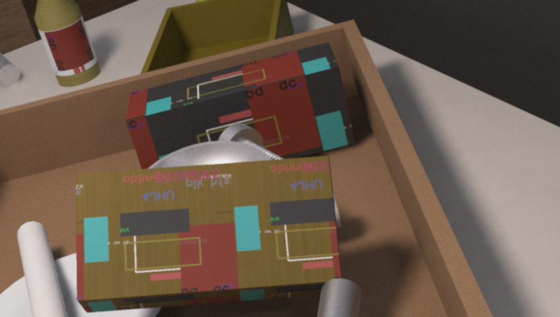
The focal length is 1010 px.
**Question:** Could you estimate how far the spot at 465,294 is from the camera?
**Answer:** Approximately 59.8 cm.

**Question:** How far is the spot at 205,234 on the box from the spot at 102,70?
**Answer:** It comes to 59.6 cm.

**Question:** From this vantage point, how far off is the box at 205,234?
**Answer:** The camera is 68.1 cm from the box at 205,234.

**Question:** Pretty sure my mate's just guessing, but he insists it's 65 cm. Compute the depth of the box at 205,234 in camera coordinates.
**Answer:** Estimated at 68.1 cm.

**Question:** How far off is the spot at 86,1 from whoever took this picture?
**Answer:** It's 390.1 cm away.

